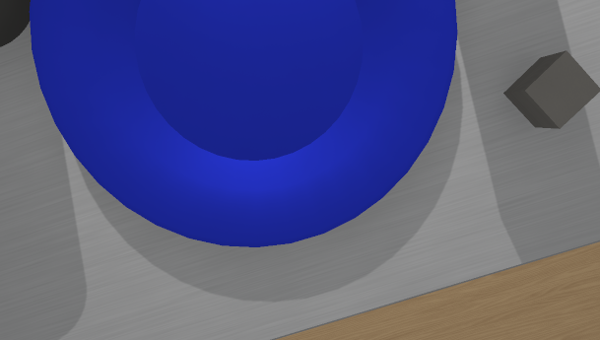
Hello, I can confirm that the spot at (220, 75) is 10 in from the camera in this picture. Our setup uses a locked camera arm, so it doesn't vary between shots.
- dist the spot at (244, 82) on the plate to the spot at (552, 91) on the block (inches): 6.5
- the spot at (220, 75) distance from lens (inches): 10
